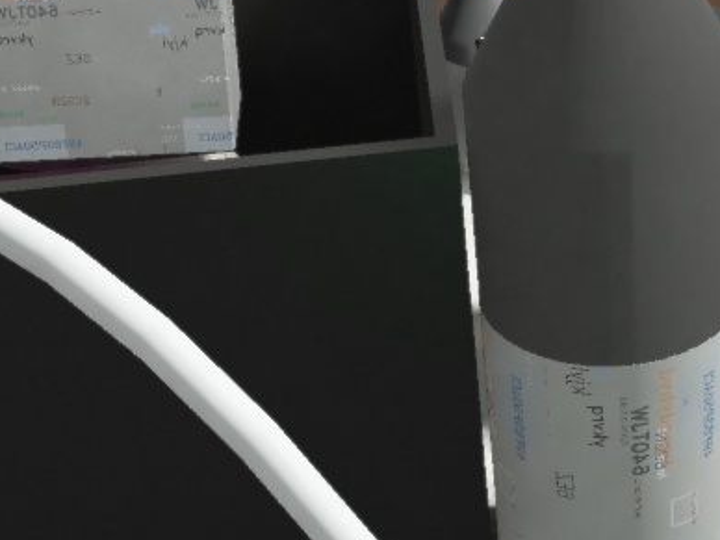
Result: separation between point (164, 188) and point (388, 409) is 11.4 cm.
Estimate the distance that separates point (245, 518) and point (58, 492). 6.6 cm.
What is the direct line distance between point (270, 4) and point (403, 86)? 8.7 cm.
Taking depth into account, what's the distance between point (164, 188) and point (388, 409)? 11.4 cm.
